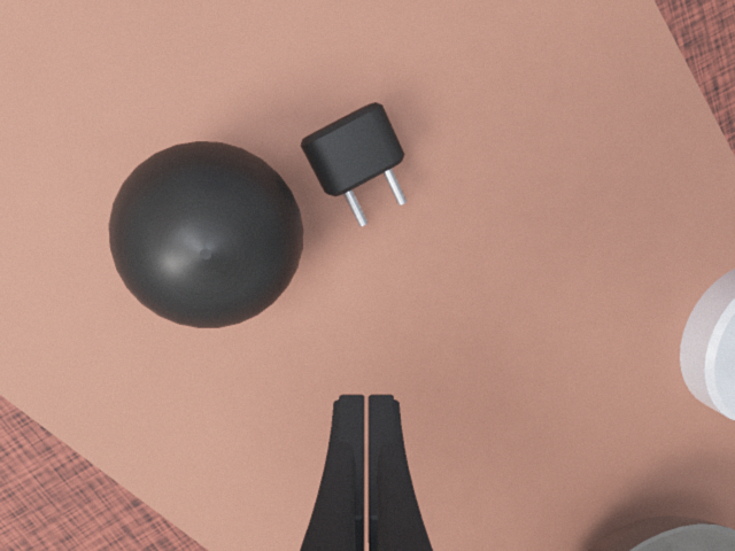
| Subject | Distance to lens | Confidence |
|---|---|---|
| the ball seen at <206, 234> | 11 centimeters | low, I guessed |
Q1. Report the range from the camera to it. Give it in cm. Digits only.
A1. 16.4

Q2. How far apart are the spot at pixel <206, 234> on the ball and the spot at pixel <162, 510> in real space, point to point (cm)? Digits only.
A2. 15.8

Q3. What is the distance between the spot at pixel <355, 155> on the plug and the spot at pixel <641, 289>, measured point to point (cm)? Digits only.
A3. 17.5

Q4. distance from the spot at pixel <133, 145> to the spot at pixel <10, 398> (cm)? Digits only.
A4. 11.8

